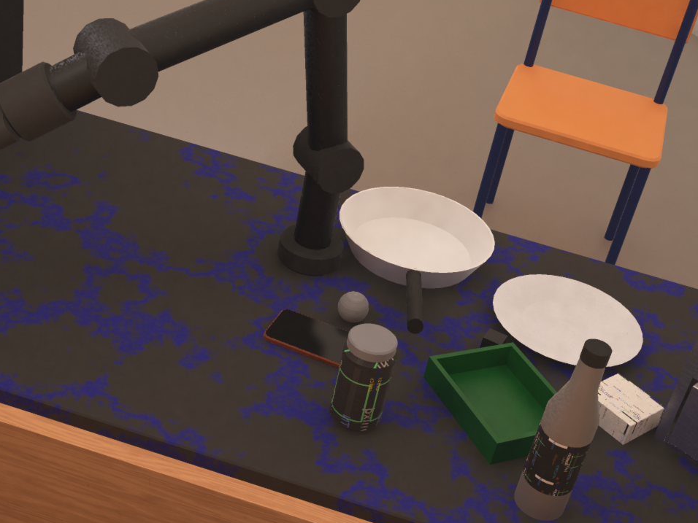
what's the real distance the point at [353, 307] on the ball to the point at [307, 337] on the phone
Around 0.08 m
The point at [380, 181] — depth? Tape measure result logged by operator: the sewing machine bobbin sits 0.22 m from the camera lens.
Around 3.45 m
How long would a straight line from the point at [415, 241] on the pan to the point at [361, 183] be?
Around 1.69 m
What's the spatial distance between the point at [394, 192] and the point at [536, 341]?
Around 0.37 m
